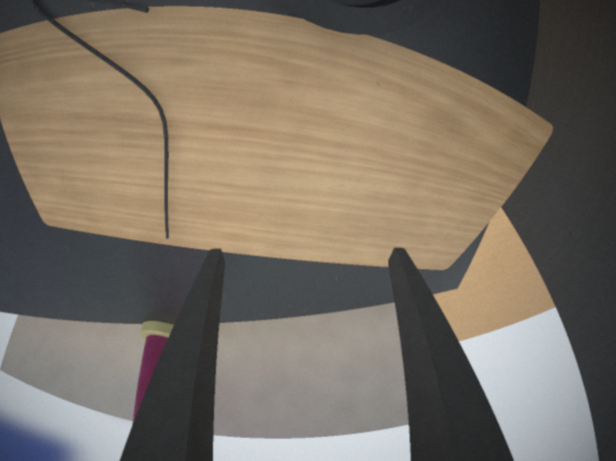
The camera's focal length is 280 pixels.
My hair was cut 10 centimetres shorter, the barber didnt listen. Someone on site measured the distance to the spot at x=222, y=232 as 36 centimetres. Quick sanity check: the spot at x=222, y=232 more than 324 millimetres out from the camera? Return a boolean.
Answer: True
